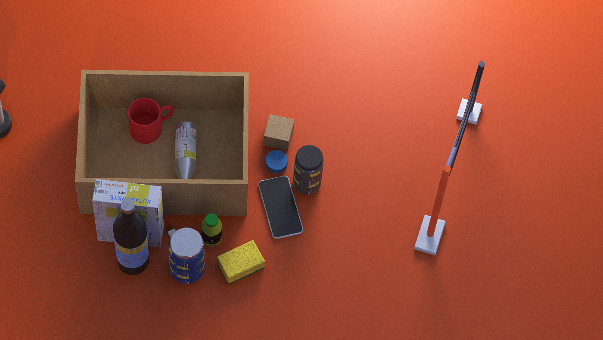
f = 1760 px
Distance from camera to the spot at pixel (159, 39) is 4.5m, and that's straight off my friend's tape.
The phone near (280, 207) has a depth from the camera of 4.29m.
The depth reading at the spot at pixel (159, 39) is 4.5m.
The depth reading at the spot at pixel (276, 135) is 4.33m.
